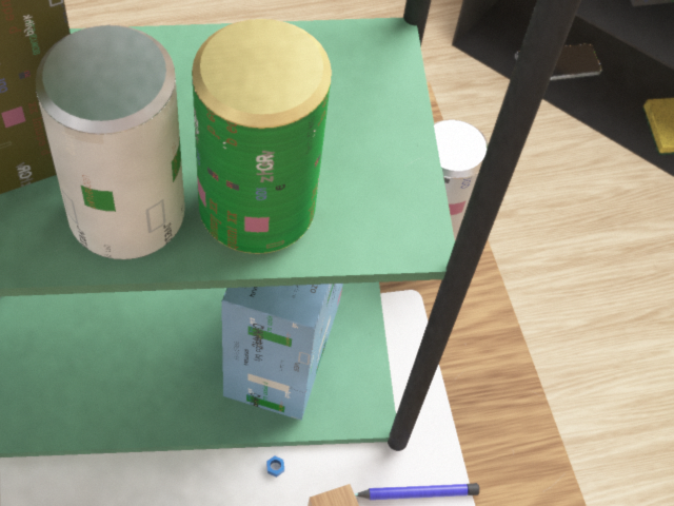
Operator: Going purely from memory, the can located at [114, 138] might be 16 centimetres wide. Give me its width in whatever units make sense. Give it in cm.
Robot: Probably around 6.3 centimetres.
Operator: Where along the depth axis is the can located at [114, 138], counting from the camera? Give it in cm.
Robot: The camera is 49.1 centimetres from the can located at [114, 138].
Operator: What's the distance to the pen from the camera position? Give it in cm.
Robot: Depth: 77.9 centimetres.
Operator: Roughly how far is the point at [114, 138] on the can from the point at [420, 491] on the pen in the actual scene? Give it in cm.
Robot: That's roughly 41.4 centimetres.
